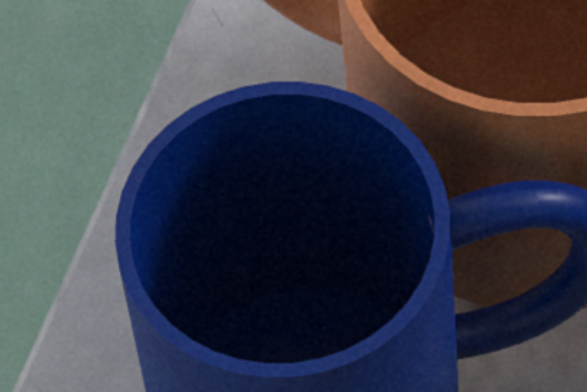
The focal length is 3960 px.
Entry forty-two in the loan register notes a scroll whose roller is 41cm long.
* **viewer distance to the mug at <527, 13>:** 91cm
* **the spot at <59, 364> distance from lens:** 88cm
